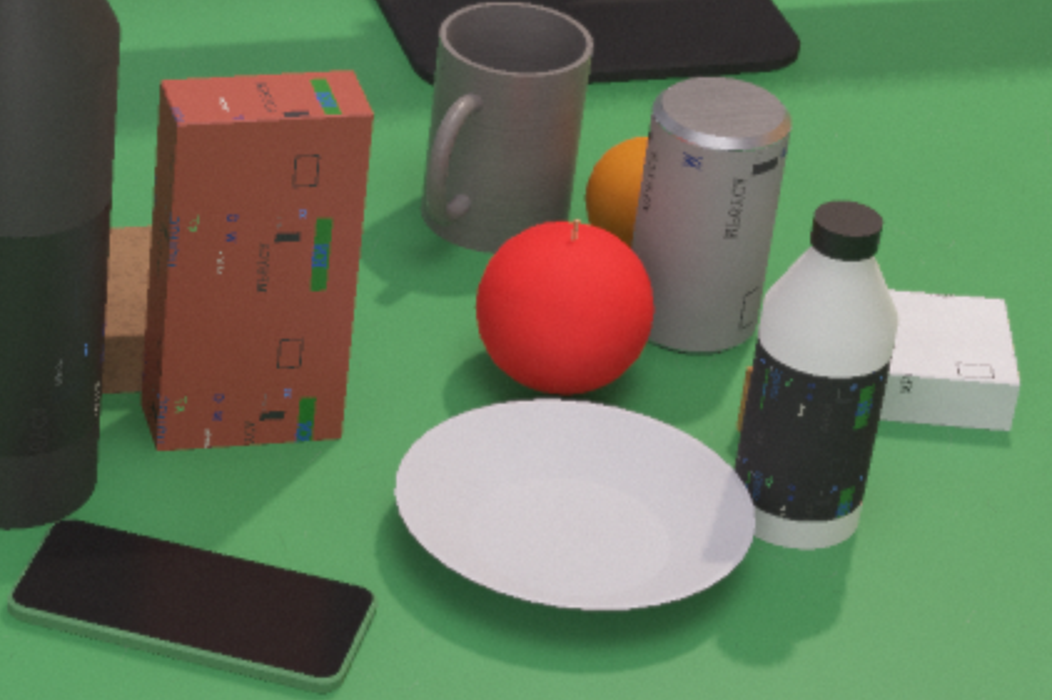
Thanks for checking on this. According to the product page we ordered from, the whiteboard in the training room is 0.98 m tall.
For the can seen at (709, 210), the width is 0.06 m.
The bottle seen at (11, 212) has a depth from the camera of 1.63 m.
